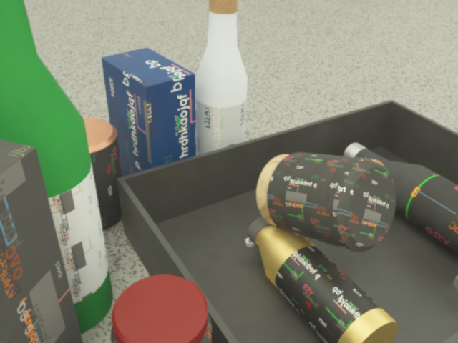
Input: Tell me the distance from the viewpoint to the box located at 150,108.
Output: 45.8 centimeters
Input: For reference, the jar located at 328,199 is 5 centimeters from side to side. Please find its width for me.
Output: 5 centimeters
